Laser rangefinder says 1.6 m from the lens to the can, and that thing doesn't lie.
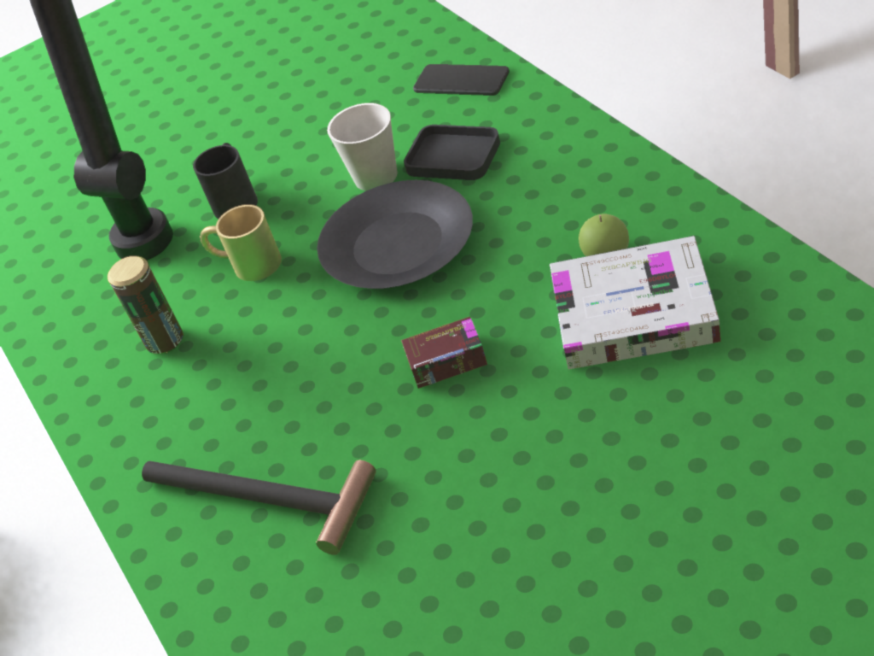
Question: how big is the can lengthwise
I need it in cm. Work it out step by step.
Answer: Depth ~ 160.0 cm (from the question)
Opposite edges: (122, 260), (169, 351)
Span in the image = sqrt((169 - 122)**2 + (351 - 260)**2) = 102 px
Focal length ~ 1250 px
True span = depth * span in the image / focal length = 160.0 * 102 / 1250 = 13.1 cm
